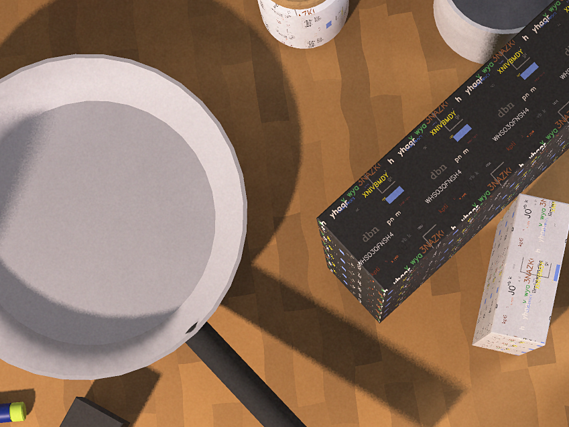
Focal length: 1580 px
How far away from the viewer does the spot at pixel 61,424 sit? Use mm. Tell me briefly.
1139 mm from the camera.
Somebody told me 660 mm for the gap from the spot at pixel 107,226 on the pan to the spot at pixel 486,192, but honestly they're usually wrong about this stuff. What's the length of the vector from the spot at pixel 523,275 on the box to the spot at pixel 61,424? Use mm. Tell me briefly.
359 mm
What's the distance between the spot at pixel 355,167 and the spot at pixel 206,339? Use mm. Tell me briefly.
That's roughly 176 mm.
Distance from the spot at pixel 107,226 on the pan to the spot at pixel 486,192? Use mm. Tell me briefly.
Just about 392 mm.
